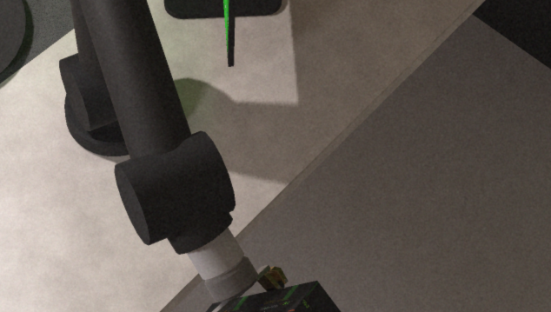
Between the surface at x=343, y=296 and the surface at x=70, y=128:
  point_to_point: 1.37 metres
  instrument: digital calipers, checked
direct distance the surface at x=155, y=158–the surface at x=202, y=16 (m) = 0.71
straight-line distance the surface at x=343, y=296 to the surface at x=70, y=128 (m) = 1.37
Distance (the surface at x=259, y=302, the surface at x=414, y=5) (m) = 0.84
